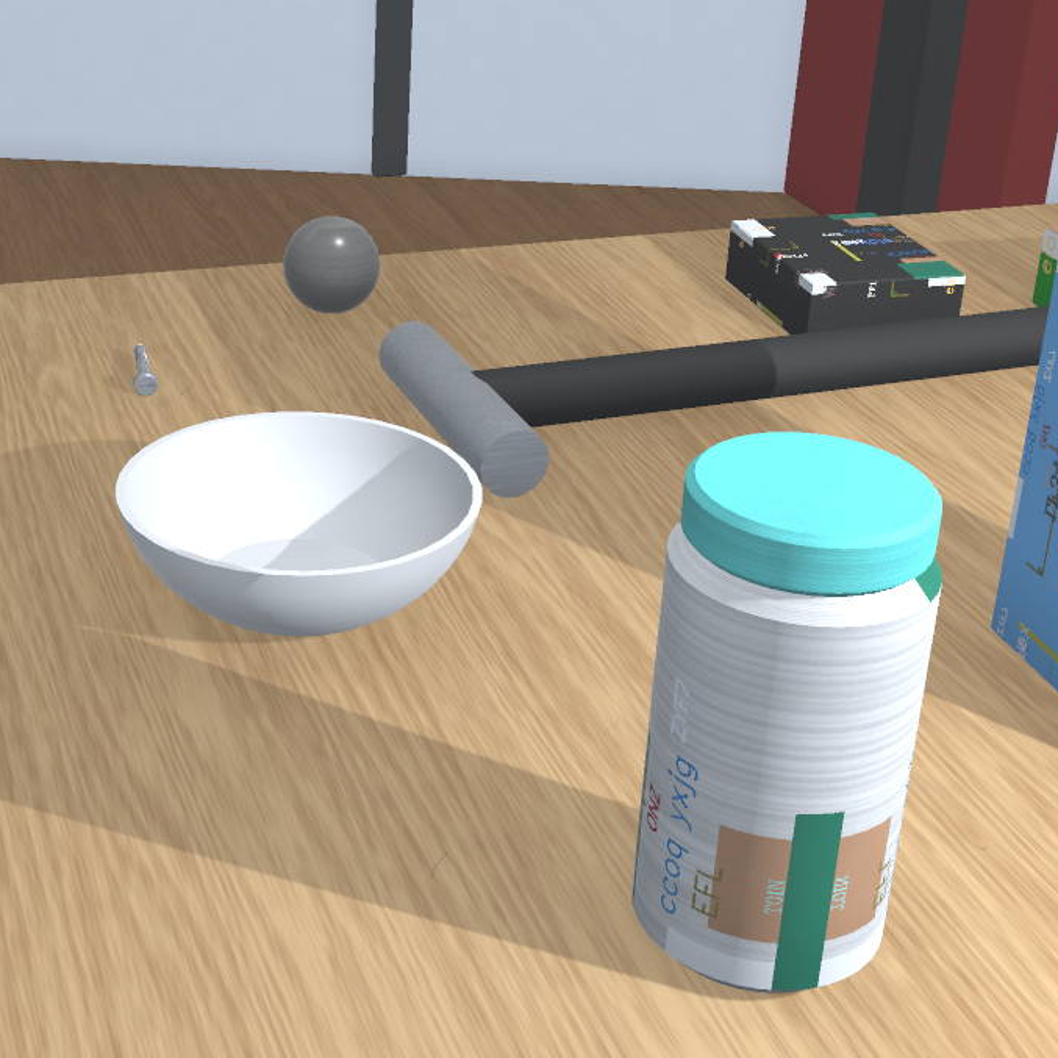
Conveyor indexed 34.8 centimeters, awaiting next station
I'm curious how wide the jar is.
roughly 6 centimeters
